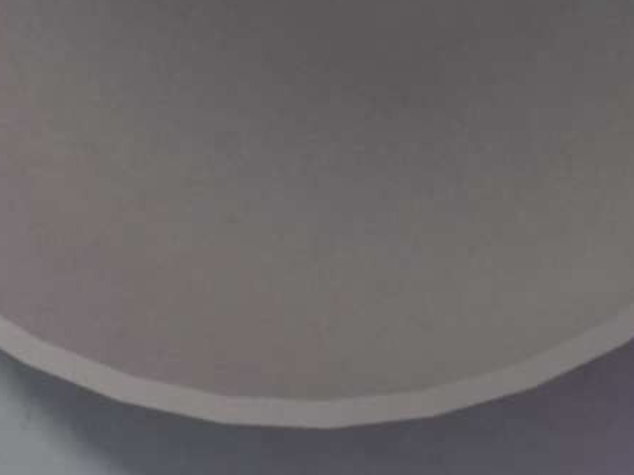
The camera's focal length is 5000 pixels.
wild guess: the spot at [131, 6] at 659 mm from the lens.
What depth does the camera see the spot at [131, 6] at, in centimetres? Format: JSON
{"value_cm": 56.8}
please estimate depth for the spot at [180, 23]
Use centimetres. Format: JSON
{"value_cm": 56.7}
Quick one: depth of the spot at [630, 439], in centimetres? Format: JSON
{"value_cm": 55.2}
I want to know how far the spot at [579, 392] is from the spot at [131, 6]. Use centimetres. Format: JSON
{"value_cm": 6.8}
